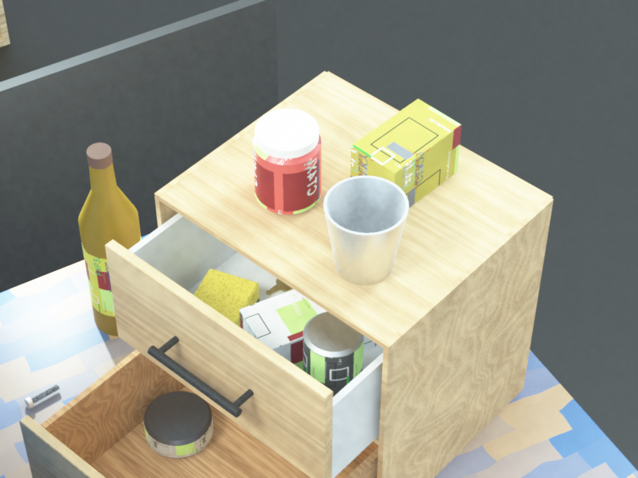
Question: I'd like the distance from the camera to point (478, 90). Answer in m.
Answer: I'd say 3.59 meters.

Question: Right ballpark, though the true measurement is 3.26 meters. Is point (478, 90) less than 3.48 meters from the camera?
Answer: yep

